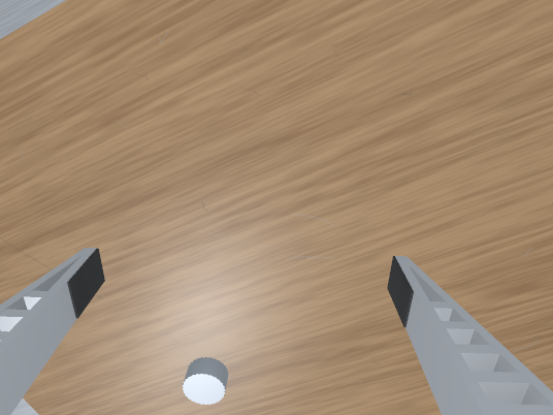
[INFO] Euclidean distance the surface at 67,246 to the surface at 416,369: 22.8 centimetres
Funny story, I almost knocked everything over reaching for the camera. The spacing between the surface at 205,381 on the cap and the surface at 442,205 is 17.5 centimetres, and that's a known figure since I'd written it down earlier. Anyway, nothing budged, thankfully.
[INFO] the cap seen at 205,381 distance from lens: 23.2 centimetres
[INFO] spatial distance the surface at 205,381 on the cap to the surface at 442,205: 17.5 centimetres
